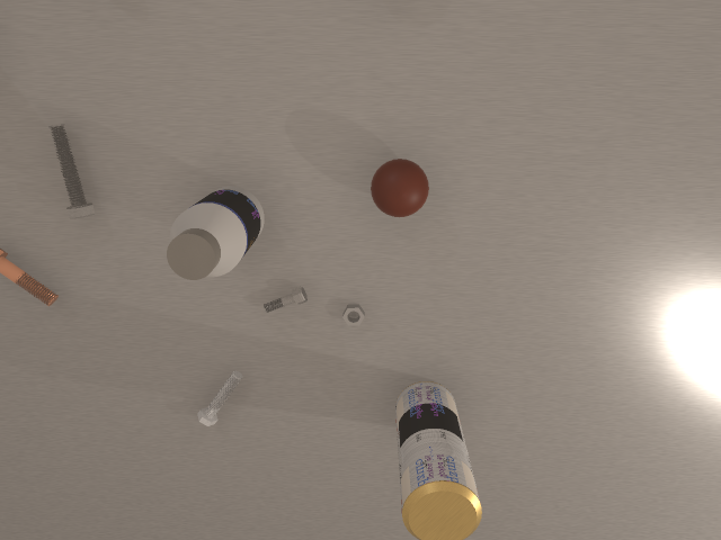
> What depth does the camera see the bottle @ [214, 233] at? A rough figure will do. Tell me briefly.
Along the camera's viewing axis, the bottle @ [214, 233] is 35 cm out.
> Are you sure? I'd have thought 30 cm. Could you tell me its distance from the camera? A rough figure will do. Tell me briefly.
The range from the camera to the bottle @ [214, 233] is 35 cm.
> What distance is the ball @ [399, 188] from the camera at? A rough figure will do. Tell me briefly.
The depth of the ball @ [399, 188] is 38 cm.
